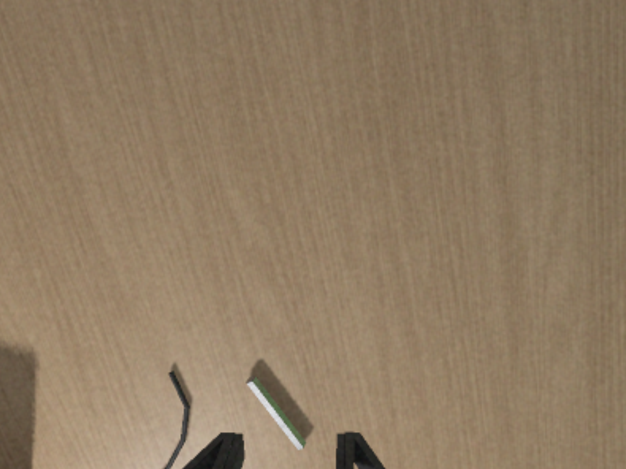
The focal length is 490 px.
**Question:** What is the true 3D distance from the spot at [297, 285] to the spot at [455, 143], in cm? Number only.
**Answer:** 10

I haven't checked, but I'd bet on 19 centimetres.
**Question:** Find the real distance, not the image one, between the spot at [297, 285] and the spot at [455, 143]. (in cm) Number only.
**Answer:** 10

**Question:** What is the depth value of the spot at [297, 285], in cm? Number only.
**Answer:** 24.2

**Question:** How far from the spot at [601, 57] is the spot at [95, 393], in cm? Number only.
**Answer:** 29.6

